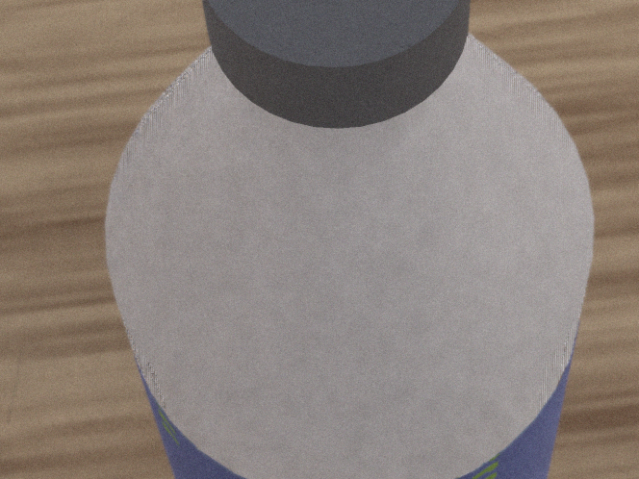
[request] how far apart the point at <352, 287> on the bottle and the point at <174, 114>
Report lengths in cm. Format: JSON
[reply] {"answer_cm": 3.4}
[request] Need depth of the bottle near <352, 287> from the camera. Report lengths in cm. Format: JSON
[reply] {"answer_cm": 23.4}
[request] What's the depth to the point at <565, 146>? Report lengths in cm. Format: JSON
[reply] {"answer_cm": 26.3}
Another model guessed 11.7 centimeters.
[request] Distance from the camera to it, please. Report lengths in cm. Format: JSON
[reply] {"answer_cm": 26.3}
